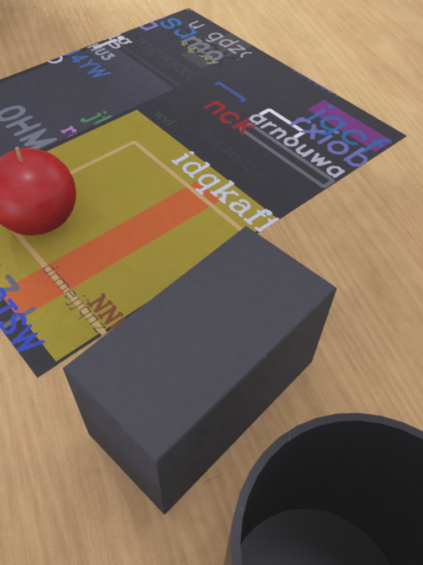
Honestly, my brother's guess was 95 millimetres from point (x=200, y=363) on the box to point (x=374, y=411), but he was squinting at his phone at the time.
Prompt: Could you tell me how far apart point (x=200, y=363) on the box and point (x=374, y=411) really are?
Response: approx. 131 millimetres

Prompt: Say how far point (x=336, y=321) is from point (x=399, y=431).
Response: approx. 169 millimetres

